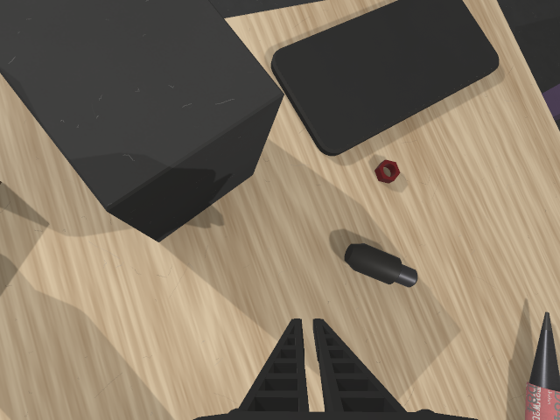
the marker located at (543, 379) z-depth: 201 millimetres
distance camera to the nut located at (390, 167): 220 millimetres
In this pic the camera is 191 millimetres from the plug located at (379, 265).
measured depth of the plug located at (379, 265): 191 millimetres
